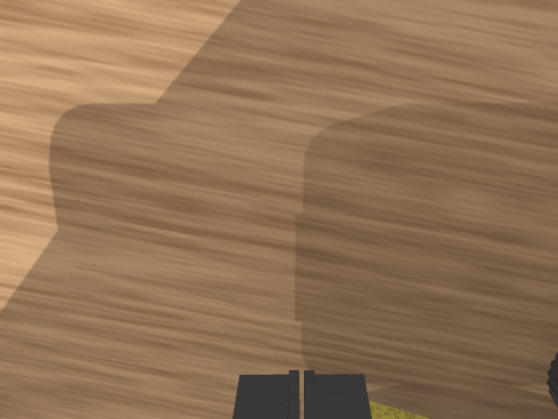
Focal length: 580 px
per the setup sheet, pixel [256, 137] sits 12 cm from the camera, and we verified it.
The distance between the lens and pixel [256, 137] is 12 cm.
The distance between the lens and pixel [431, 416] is 13.7 cm.
